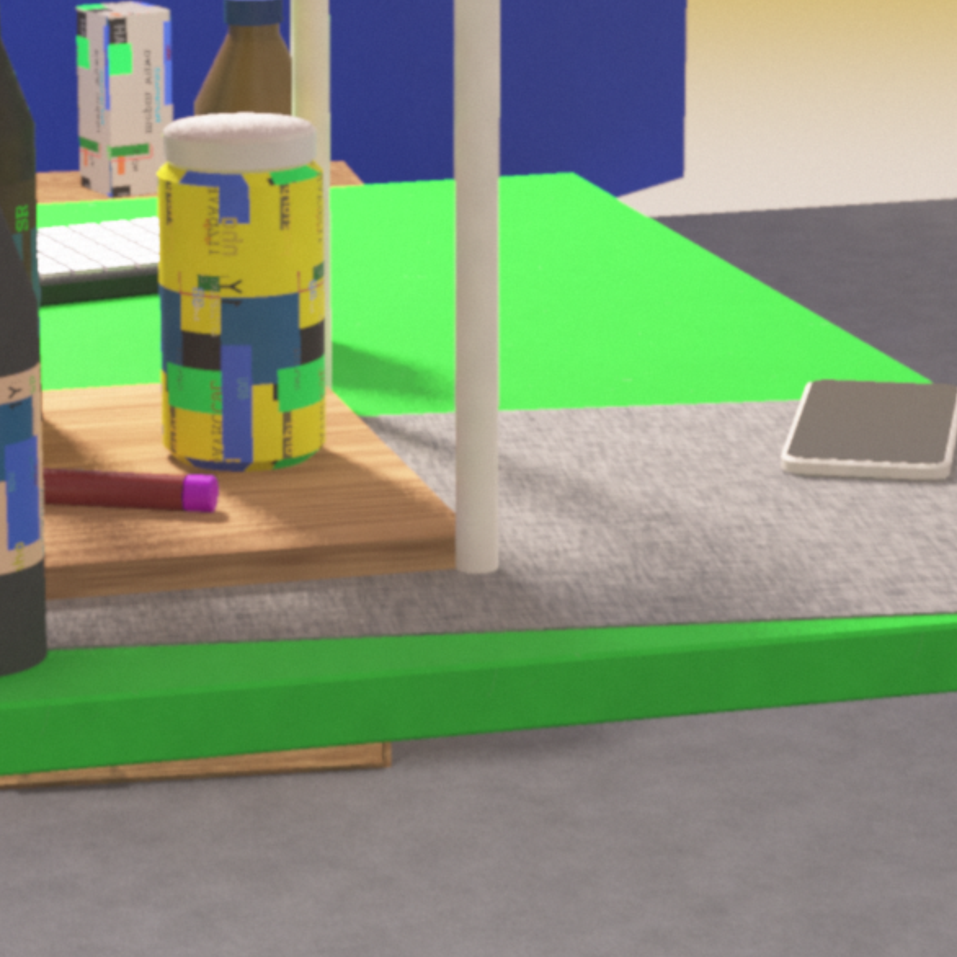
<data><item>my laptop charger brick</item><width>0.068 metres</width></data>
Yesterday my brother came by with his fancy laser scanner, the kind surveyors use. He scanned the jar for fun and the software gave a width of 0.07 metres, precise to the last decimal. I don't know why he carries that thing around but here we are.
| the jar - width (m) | 0.07 |
